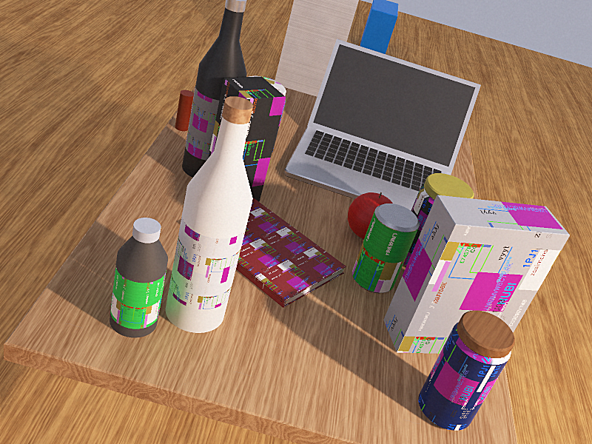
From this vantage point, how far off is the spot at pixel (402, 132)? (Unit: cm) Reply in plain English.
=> Around 135.8 cm.
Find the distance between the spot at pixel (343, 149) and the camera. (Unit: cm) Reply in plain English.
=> Depth: 132.1 cm.
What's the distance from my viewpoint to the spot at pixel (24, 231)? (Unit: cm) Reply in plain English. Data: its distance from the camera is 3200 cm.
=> Roughly 204.8 cm. The 3200 cm figure must have the wrong number or unit.
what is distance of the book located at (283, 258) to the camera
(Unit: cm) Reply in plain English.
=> Estimated at 98.6 cm.
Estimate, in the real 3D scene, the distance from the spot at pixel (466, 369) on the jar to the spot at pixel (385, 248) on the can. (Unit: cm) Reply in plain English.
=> Estimated: 24 cm.
